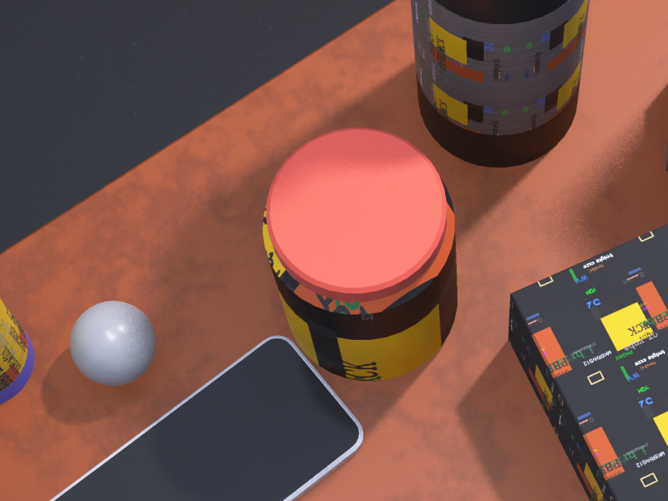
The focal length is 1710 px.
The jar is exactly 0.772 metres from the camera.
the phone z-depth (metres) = 0.857
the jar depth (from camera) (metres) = 0.772
